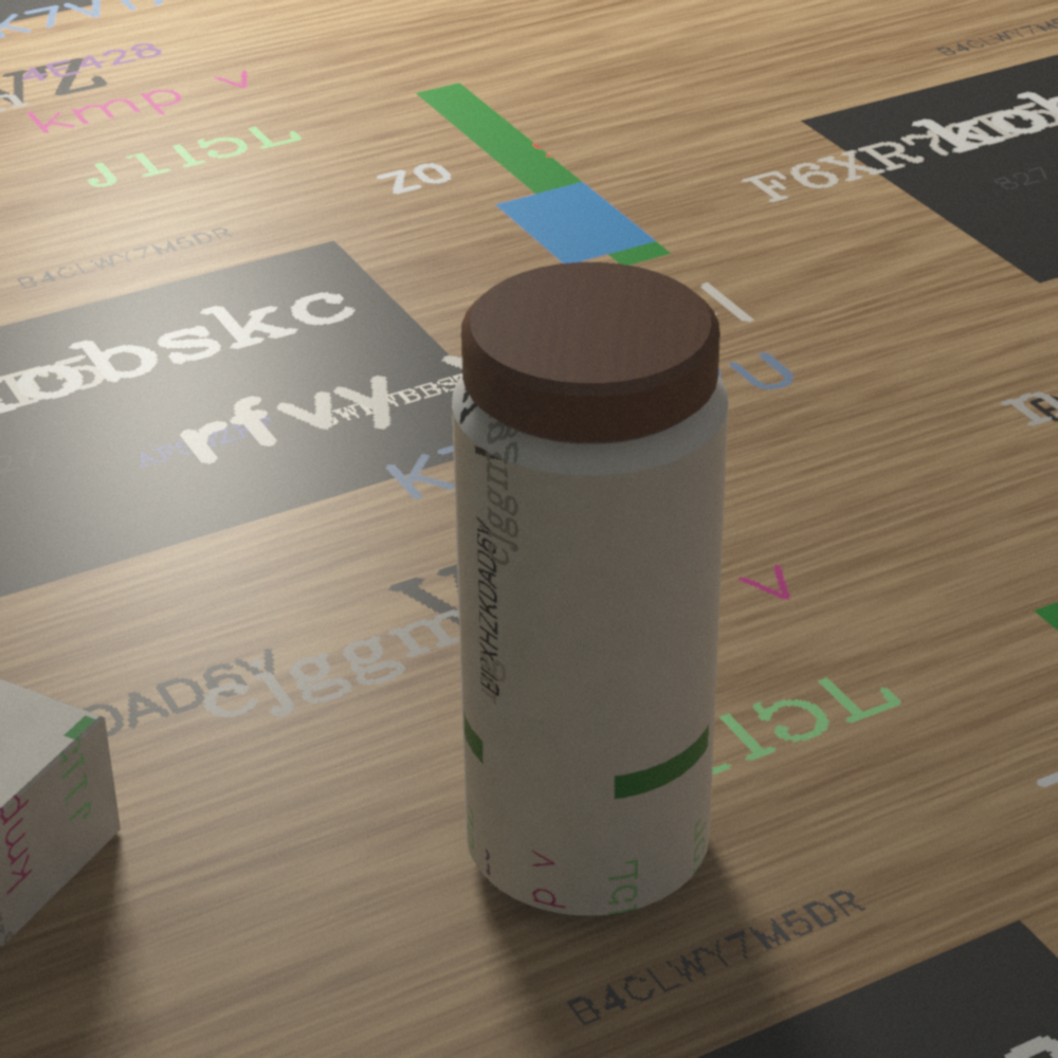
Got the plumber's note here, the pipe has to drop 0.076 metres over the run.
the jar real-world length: 0.157 metres
